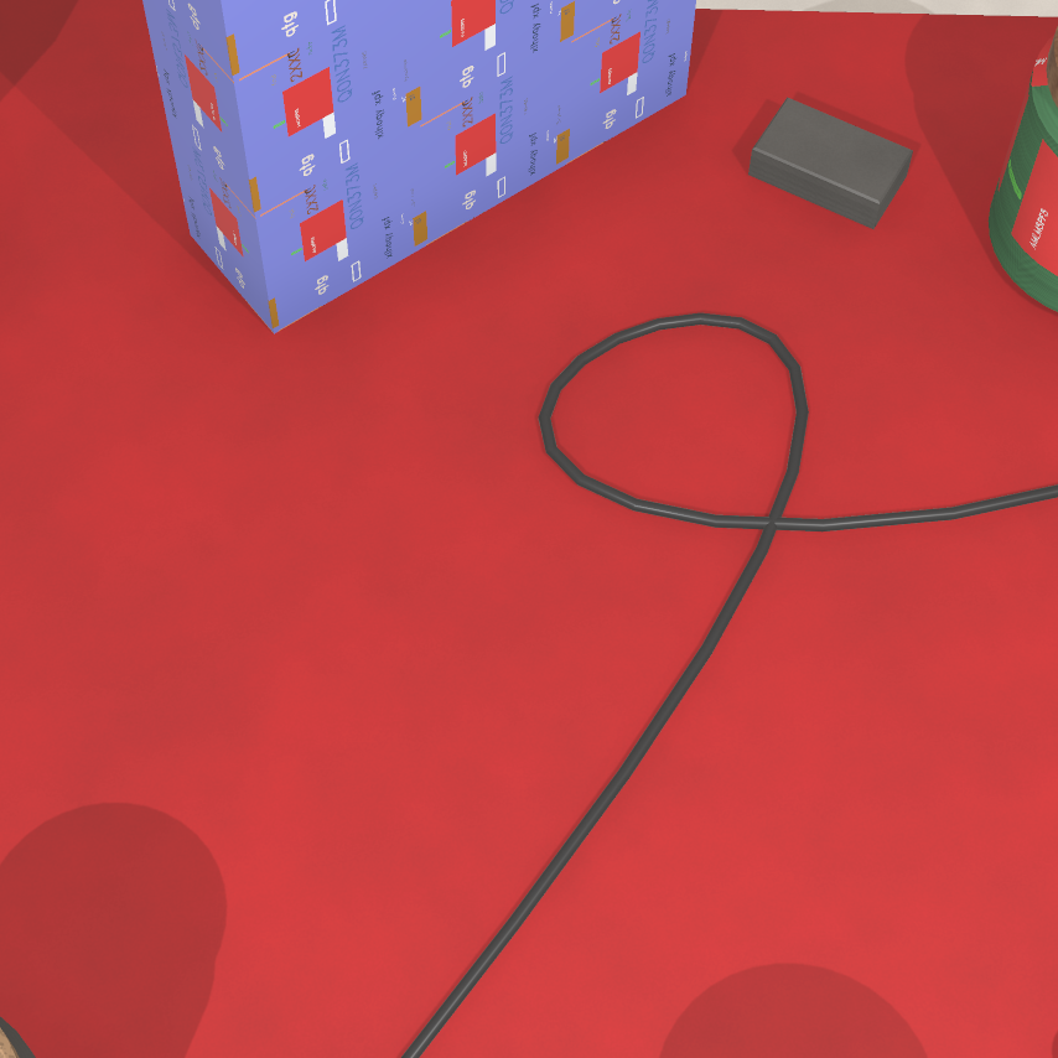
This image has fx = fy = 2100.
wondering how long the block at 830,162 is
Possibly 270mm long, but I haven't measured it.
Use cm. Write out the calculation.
Depth: about 74.6 cm
Edge pixels: (763, 134), (896, 191)
Size in the image = sqrt((896 - 763)^2 + (191 - 134)^2) = 145 px
Actual size = depth * size in the image / focal length = 74.6 * 145 / 2100 = 5.2 cm
